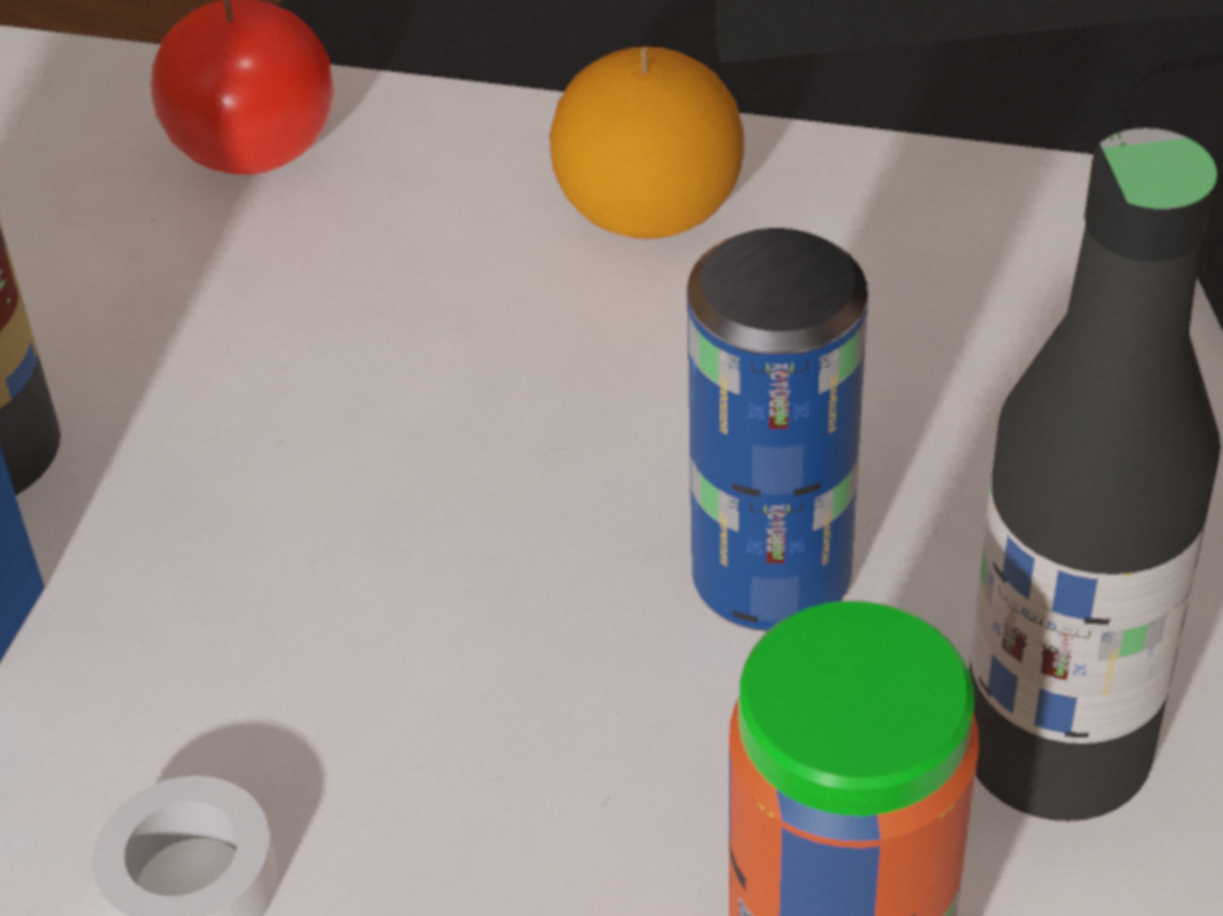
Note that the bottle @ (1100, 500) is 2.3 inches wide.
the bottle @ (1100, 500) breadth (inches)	2.3
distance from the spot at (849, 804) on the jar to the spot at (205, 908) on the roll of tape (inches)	8.3
